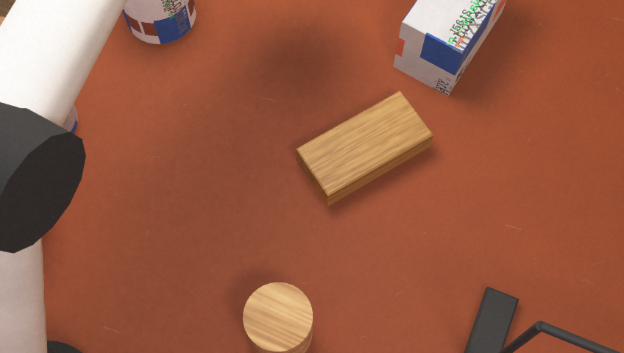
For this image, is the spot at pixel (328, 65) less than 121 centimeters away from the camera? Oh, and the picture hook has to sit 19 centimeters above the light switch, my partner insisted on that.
Yes
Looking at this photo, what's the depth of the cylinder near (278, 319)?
Its depth is about 64.2 centimeters.
